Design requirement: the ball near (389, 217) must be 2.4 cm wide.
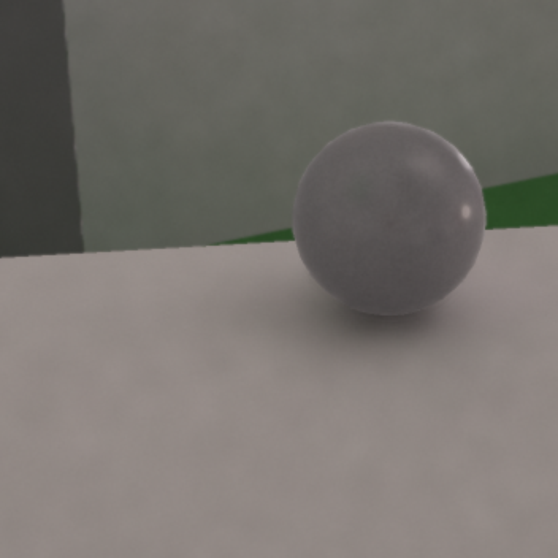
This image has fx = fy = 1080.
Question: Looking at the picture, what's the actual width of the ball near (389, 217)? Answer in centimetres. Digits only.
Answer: 4.1

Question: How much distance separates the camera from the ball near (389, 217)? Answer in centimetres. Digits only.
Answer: 21.8

